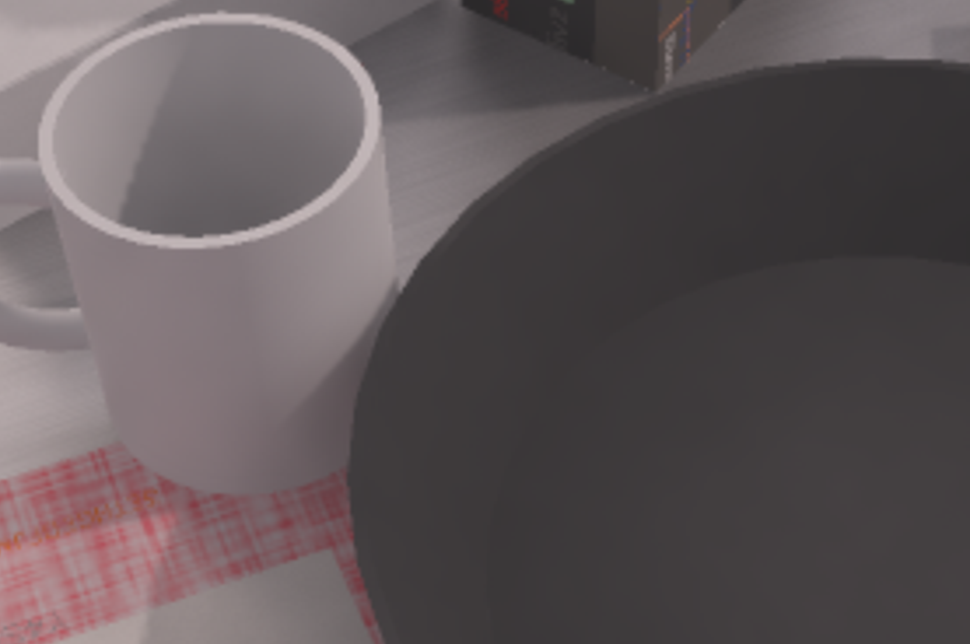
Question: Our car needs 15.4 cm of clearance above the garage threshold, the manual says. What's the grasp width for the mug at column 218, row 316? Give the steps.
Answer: Distance ~ 46.5 cm
Endpoints: (47, 108), (369, 350)
Apparent span = sqrt((369 - 47)**2 + (350 - 108)**2) = 403 px
Focal length ~ 2140 px
Real span = distance * apparent span / focal length = 46.5 * 403 / 2140 = 8.8 cm
